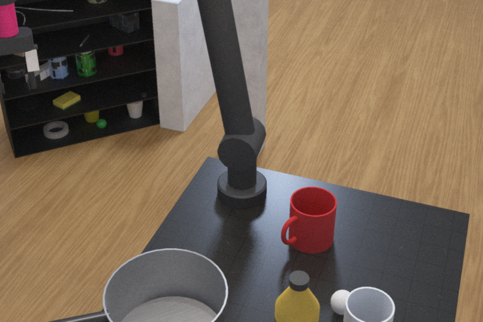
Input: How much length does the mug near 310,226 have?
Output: Roughly 0.13 metres at its longest.
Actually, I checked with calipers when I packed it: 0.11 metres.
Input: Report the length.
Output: It's 0.11 metres, as stated.
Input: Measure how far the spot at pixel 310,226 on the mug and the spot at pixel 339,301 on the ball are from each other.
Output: Straight line: 0.14 metres.
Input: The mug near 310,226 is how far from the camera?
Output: 1.14 metres.
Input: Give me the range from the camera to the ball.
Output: 1.04 metres.
